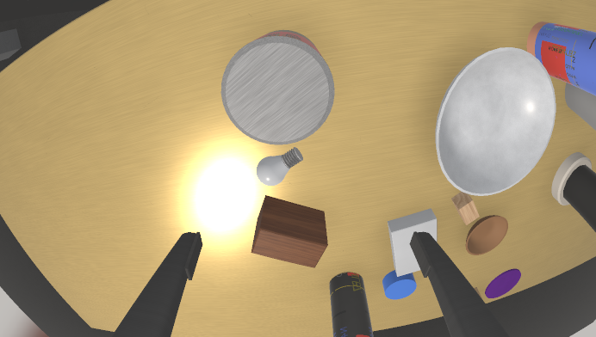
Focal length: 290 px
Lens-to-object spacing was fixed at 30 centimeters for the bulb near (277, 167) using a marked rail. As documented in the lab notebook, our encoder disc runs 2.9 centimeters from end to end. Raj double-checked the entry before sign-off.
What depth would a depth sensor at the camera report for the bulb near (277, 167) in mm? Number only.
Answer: 300
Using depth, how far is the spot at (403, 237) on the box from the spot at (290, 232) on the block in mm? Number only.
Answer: 153
